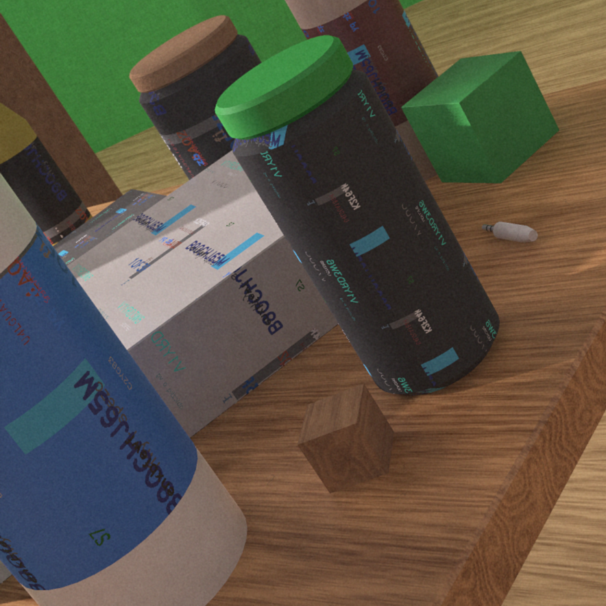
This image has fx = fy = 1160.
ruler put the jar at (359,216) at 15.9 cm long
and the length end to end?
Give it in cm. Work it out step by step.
Physical size = 15.9 cm (your figure)
There's nothing to calculate: the length is 15.9 cm.
